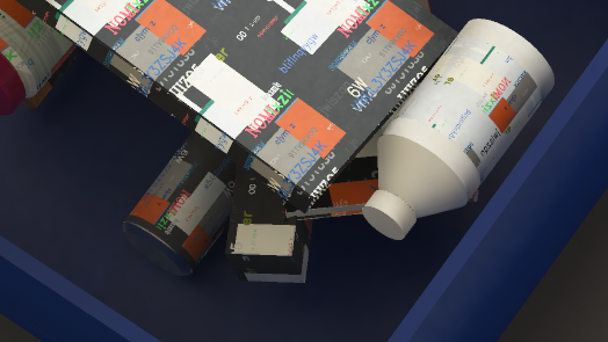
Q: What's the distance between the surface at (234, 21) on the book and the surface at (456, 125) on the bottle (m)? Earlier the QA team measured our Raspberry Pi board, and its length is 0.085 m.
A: 0.14 m.
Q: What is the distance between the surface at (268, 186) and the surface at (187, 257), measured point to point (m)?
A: 0.16 m.
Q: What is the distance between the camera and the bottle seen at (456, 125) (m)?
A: 2.15 m.
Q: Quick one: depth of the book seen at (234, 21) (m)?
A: 2.16 m.
